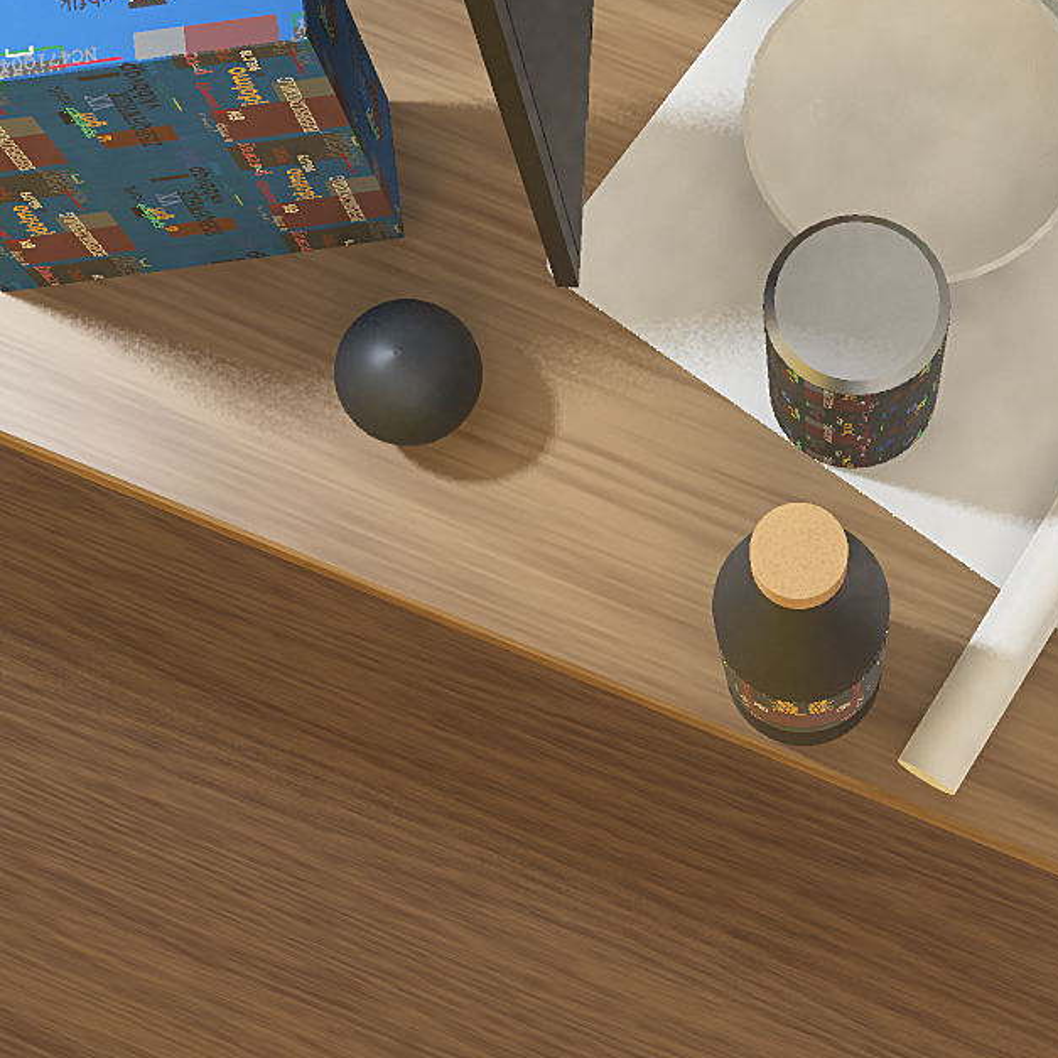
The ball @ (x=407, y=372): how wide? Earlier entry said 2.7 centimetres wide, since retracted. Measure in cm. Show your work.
Depth ≈ 104.5 cm
Opposite edges: (334, 372), (481, 372)
Span in pixels = 481 - 334 = 147 px
Focal length ≈ 2760 px
Real span = depth × span in pixels / focal length = 104.5 × 147 / 2760 = 5.6 cm
